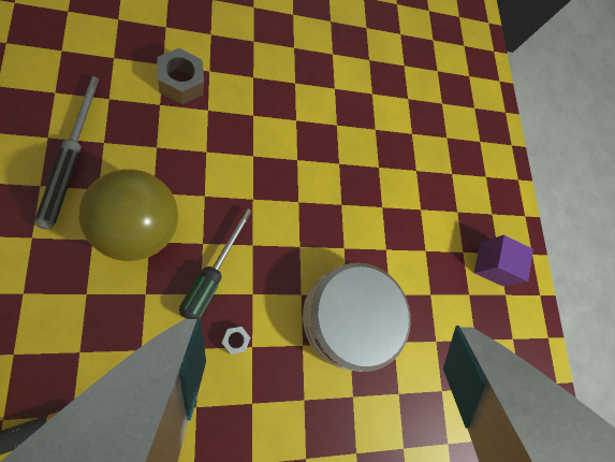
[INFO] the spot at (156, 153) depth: 34.1 centimeters
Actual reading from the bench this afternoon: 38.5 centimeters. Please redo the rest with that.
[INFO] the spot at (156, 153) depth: 38.5 centimeters
